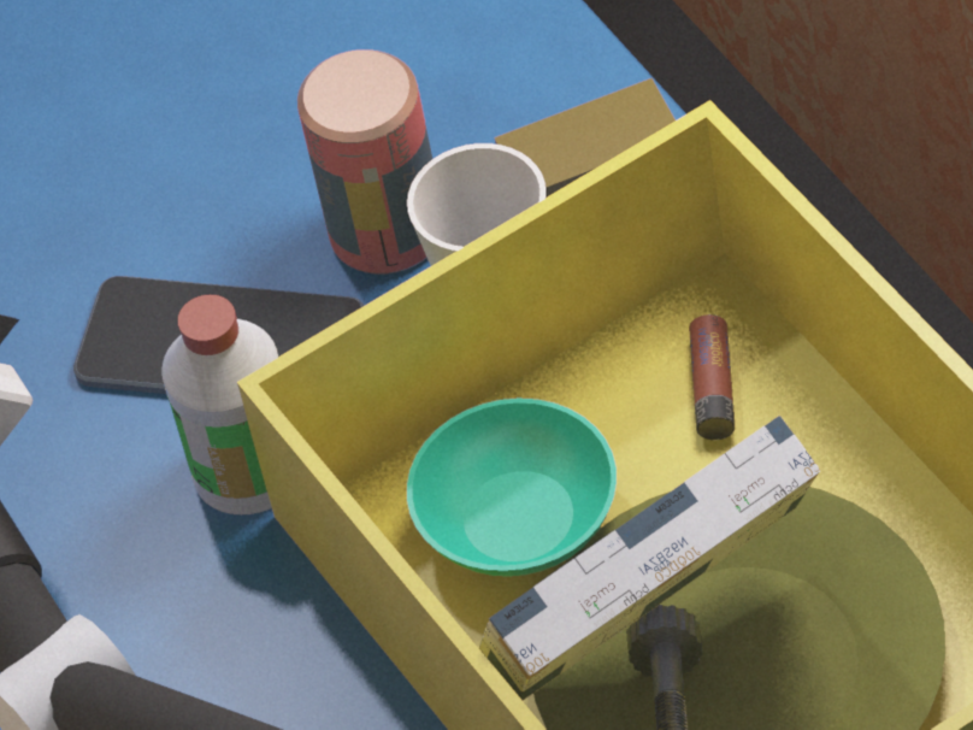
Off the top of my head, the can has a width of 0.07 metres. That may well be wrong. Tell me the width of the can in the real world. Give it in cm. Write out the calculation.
Depth ≈ 254.5 cm
Edges: (314, 175), (430, 147)
Span in pixels = √((430 − 314)² + (175 − 147)²) = 119 px
Focal length ≈ 4670 px
Actual span = depth × span in pixels ÷ focal length = 254.5 × 119 ÷ 4670 = 6.5 cm
